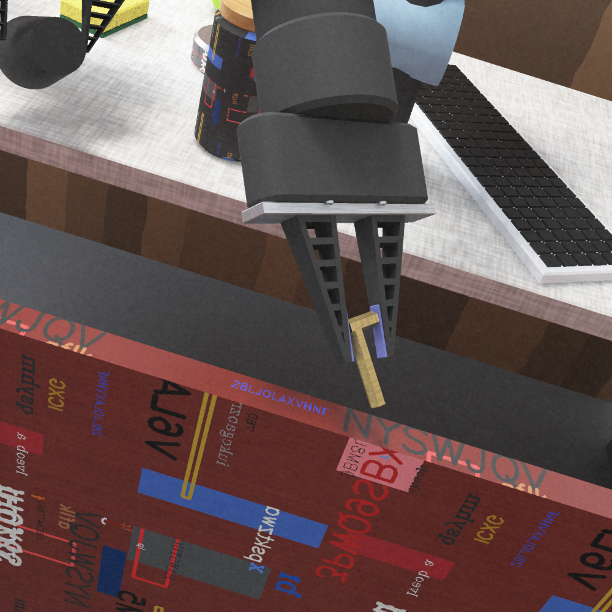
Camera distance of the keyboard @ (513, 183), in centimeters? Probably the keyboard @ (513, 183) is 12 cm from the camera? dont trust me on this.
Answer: 90.6
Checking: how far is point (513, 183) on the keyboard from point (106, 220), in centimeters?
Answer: 99.6
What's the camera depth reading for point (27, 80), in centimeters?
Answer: 74.4
